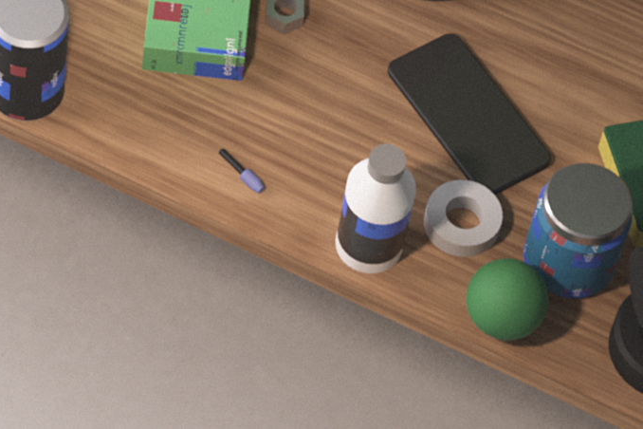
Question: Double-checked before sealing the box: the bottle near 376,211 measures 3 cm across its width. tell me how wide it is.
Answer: 3 cm.

